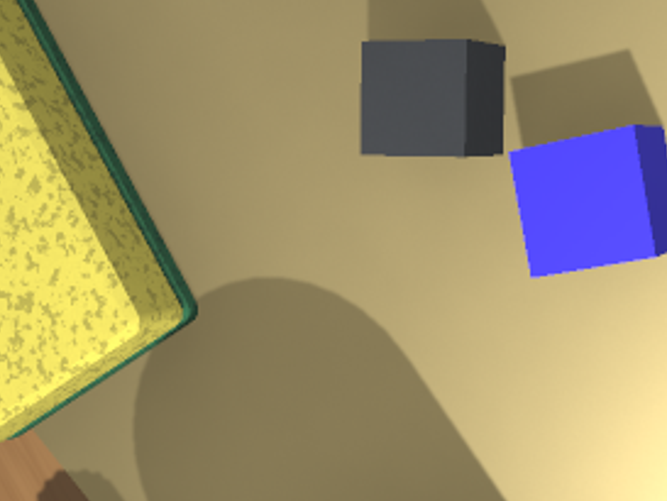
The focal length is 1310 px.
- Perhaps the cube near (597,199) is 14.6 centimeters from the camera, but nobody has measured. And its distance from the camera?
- 24.5 centimeters
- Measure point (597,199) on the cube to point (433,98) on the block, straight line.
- 3.9 centimeters
